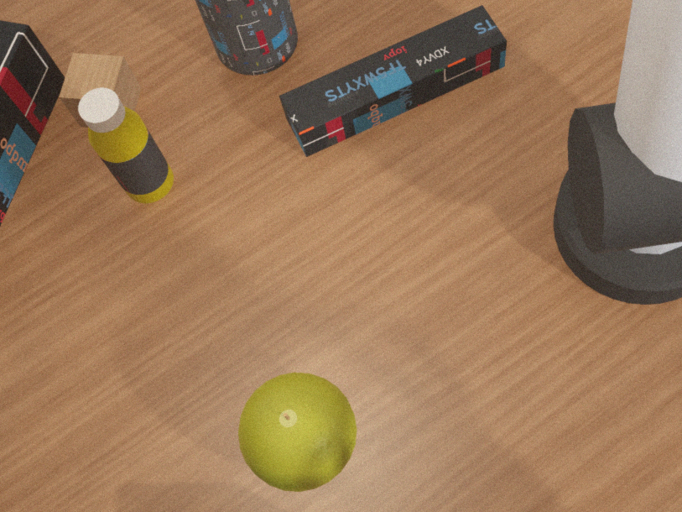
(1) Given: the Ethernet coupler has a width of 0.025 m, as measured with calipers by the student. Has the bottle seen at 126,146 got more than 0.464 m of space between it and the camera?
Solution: yes
